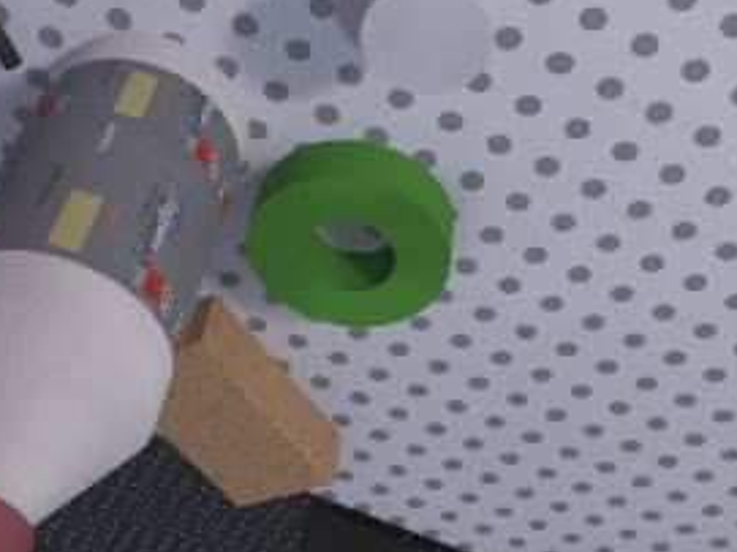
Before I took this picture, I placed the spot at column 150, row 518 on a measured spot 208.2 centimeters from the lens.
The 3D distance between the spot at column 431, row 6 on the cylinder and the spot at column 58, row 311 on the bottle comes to 11.4 centimeters.
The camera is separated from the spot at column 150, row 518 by 208.2 centimeters.
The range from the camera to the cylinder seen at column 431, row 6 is 25.9 centimeters.
